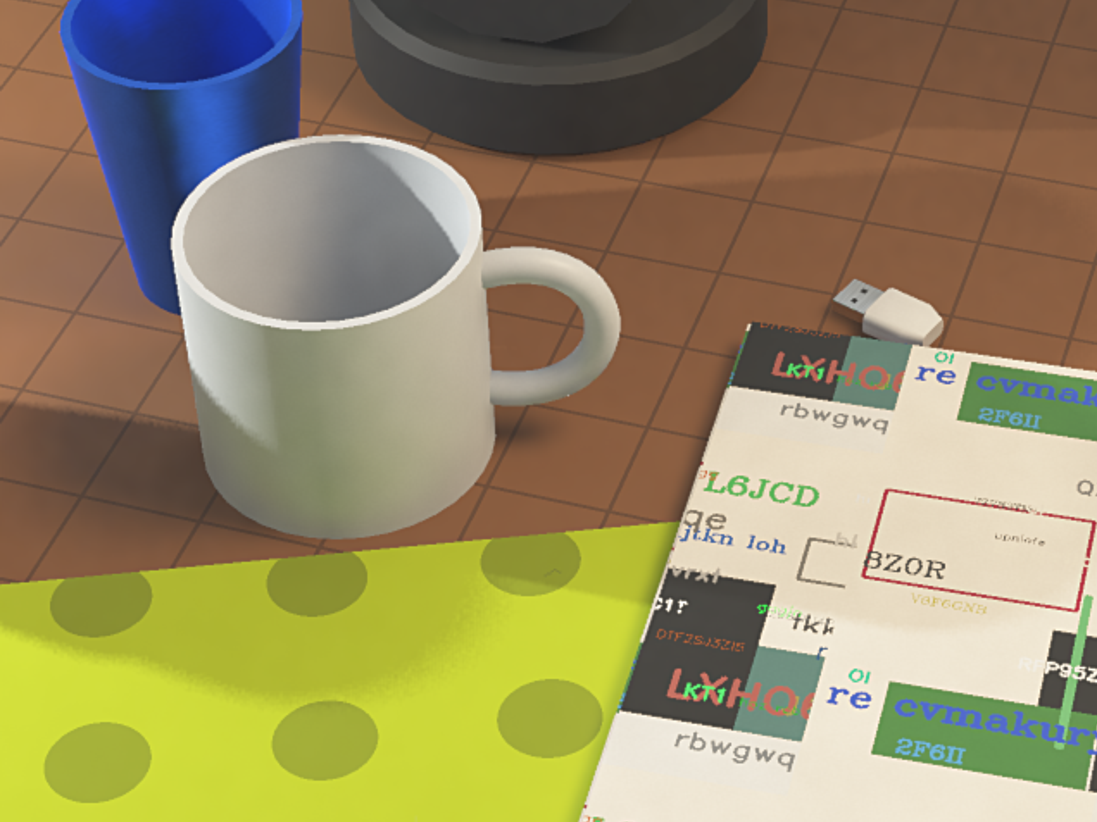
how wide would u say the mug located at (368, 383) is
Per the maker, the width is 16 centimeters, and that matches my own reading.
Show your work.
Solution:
Real span = 16.0 cm (from the question)
So the width is 16.0 cm.
